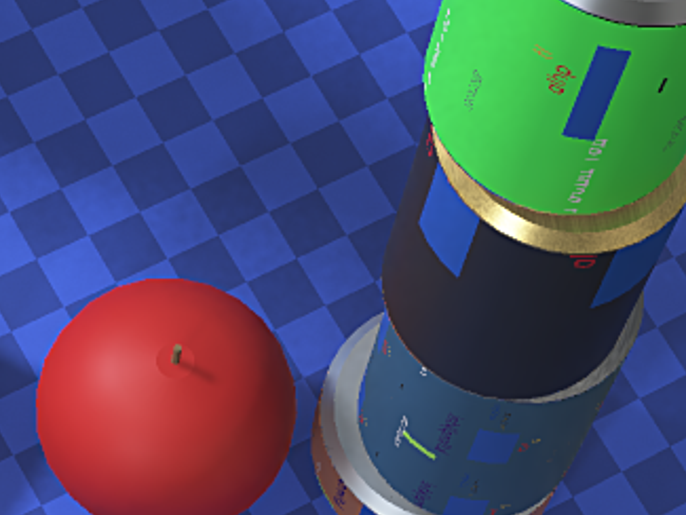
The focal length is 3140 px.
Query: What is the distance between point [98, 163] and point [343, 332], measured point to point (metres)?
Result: About 0.104 m.
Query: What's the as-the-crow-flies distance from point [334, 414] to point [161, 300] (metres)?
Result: approx 0.073 m
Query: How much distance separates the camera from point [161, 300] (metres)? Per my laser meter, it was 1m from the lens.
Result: That's given as 1 m.
